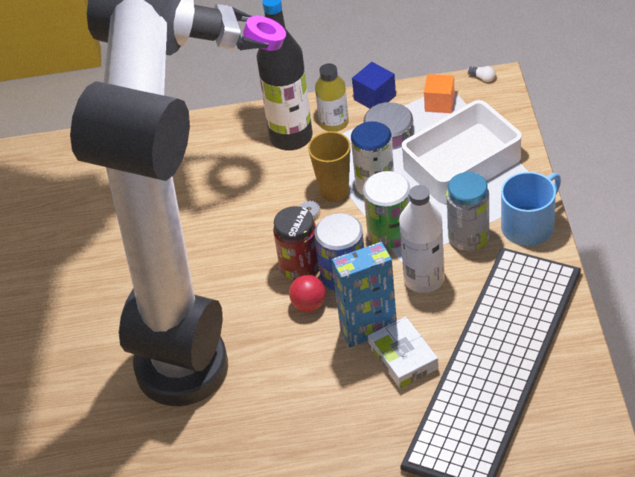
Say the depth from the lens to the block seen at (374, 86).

Roughly 2.61 m

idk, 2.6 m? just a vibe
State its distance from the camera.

Roughly 2.61 m

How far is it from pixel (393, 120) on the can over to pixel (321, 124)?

Roughly 0.13 m

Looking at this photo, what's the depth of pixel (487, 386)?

Roughly 2.22 m

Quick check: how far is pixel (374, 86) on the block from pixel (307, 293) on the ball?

Roughly 0.46 m

